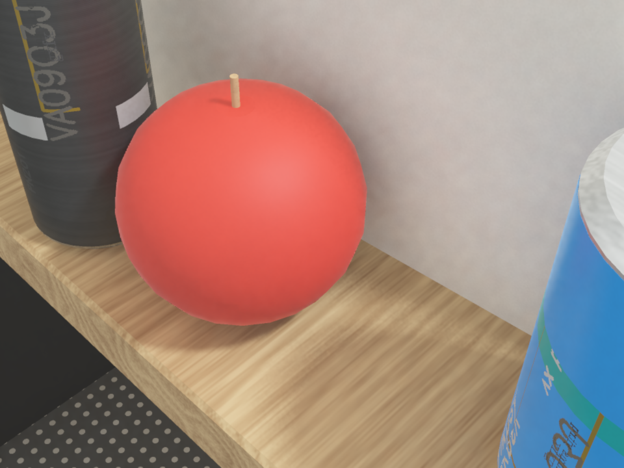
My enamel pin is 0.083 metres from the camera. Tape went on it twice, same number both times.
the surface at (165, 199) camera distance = 0.23 metres
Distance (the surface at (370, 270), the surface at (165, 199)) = 0.094 metres
